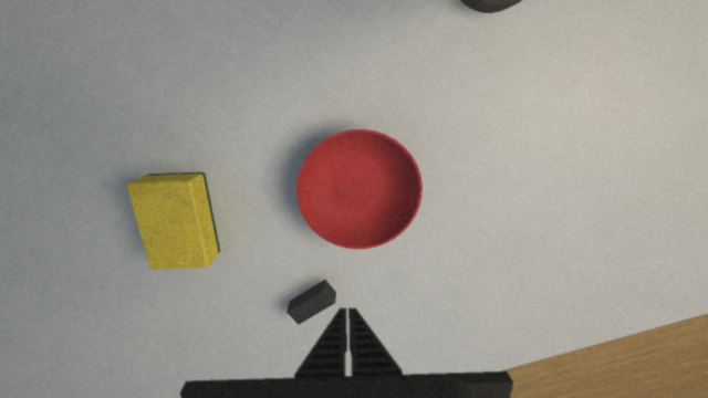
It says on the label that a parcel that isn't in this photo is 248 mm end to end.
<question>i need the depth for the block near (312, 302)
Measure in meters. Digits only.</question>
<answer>0.398</answer>
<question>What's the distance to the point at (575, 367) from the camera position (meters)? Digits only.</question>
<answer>1.369</answer>
